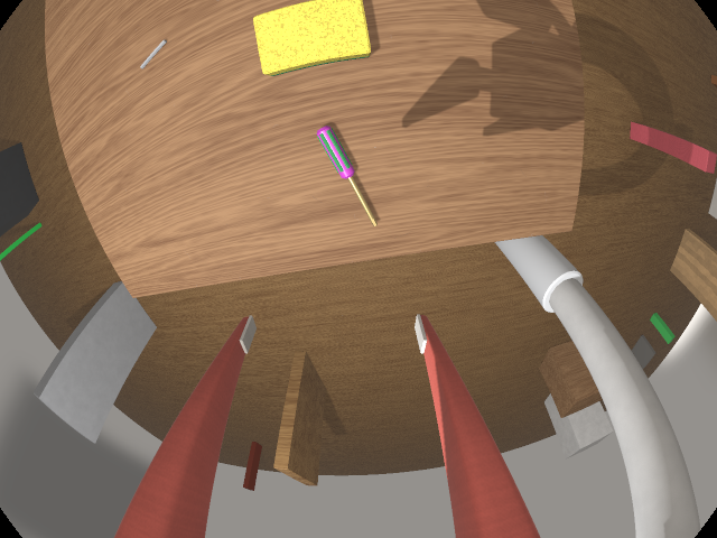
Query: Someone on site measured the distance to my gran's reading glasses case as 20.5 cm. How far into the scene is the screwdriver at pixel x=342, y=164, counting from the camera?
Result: 26.1 cm.
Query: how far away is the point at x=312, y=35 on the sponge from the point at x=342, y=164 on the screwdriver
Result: 13.7 cm.
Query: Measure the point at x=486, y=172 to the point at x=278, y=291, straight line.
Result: 106.4 cm.
